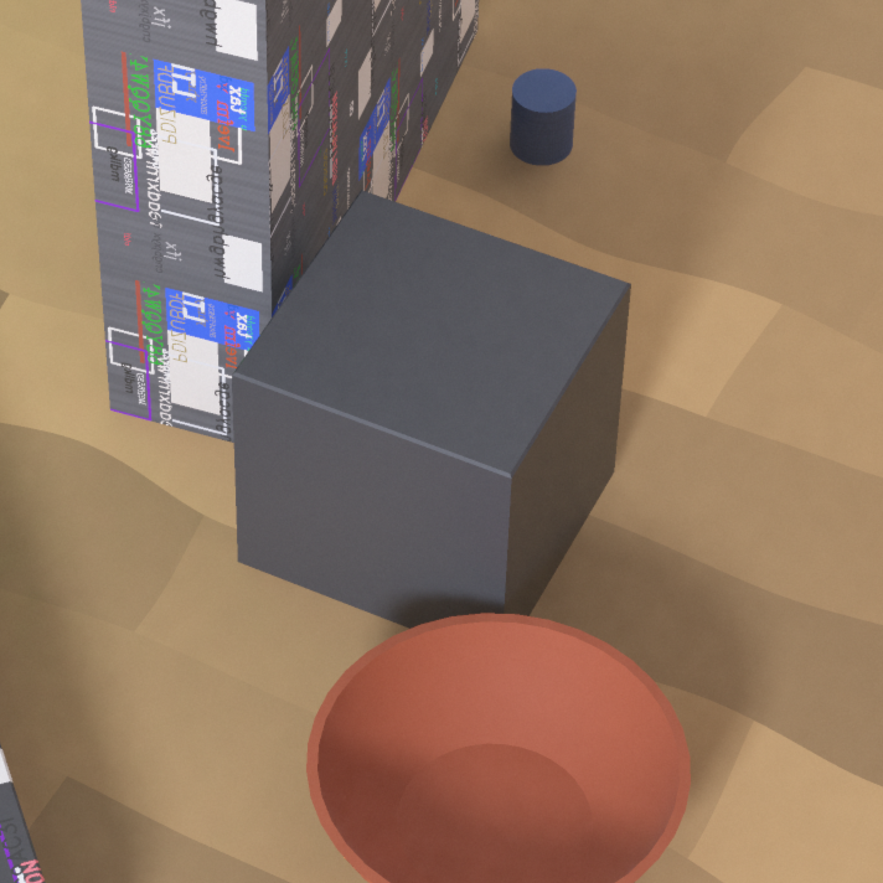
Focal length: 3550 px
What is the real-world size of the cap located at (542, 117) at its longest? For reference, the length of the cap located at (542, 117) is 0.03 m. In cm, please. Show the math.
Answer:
Physical size ≈ 3.0 cm, as given
There's nothing to calculate: the length is 3.0 cm.
